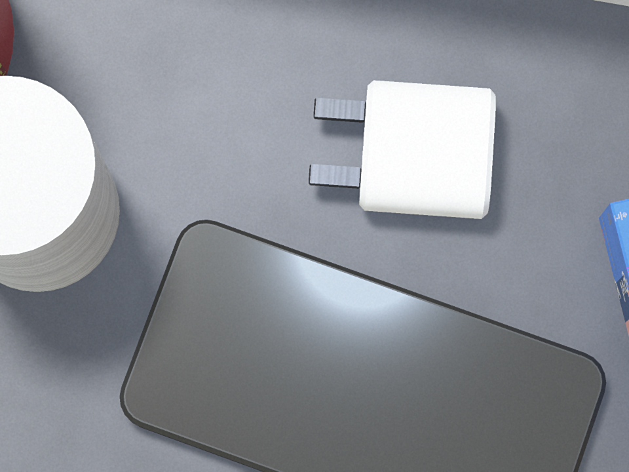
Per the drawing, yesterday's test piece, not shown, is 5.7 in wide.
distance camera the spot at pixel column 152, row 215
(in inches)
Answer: around 27.4 in
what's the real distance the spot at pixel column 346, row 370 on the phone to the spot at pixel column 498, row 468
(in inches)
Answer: around 2.3 in
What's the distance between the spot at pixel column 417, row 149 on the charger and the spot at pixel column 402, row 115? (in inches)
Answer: around 0.5 in
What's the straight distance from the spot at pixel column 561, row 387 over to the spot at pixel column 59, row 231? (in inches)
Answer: around 6.8 in
